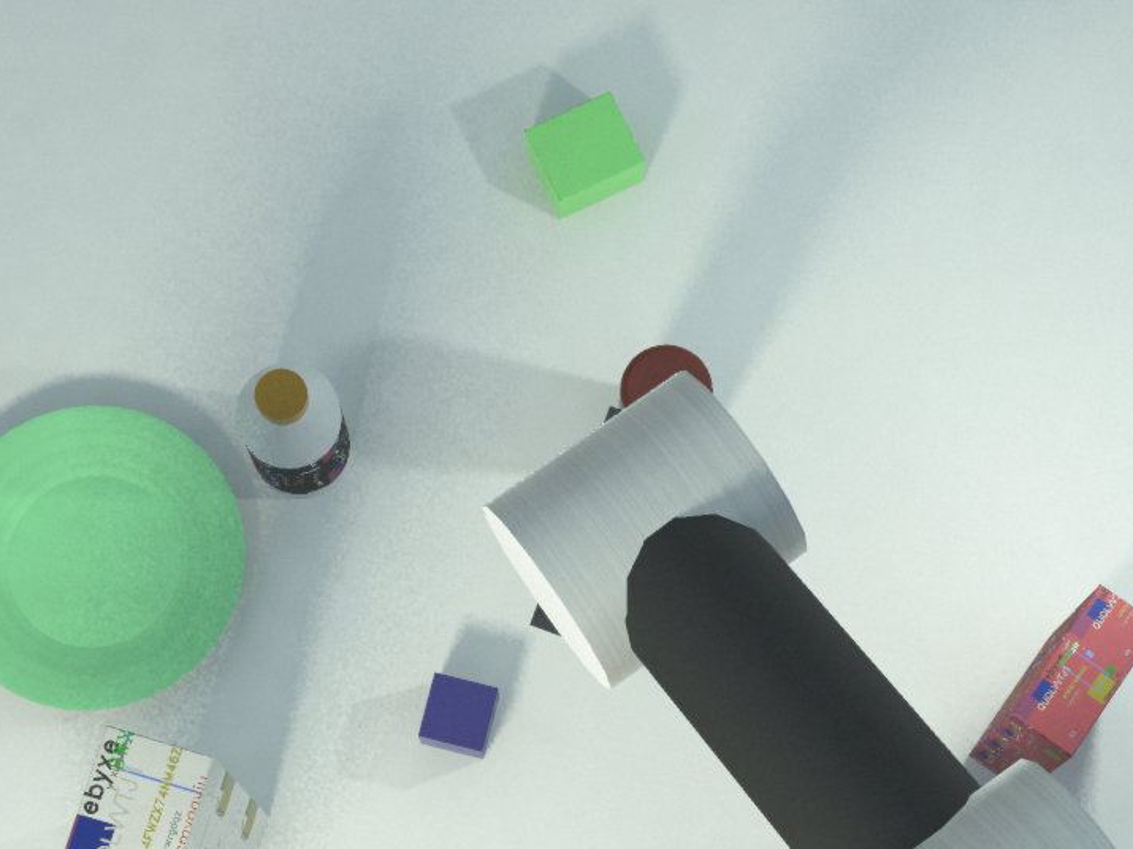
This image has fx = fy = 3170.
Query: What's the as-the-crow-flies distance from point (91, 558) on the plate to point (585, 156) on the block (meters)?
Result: 0.39 metres
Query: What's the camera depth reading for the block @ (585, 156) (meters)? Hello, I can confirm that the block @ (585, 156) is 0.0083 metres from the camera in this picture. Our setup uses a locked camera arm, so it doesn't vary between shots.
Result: 0.0083 metres can't be right. It looks like about 1.94 metres.
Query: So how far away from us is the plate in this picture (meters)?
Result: 1.92 metres
